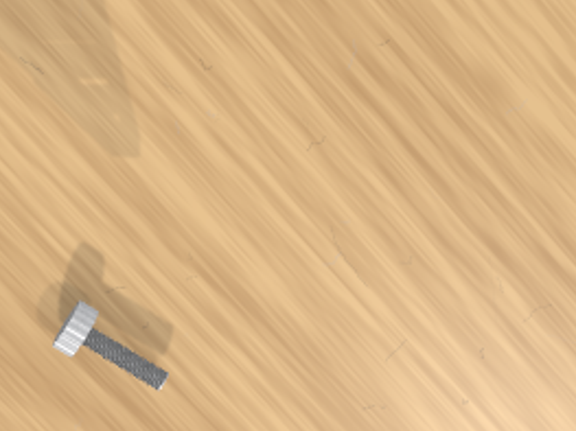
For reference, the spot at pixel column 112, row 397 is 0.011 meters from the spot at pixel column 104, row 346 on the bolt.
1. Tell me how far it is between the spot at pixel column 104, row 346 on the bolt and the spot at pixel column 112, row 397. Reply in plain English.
It's 0.011 meters.
